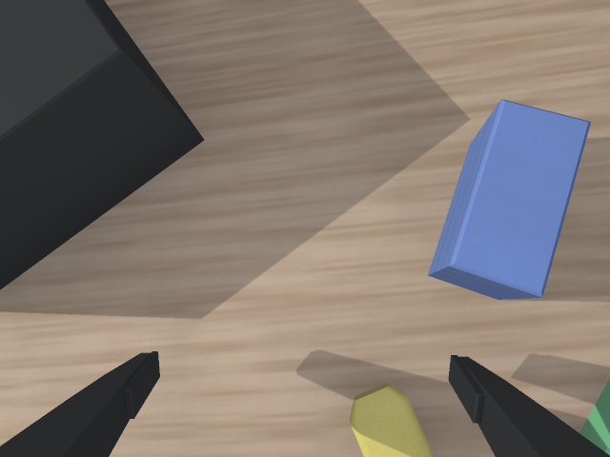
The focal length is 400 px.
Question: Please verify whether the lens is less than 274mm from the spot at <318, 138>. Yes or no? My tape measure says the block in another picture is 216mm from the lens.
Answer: Yes.

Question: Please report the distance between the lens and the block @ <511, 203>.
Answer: 127mm.

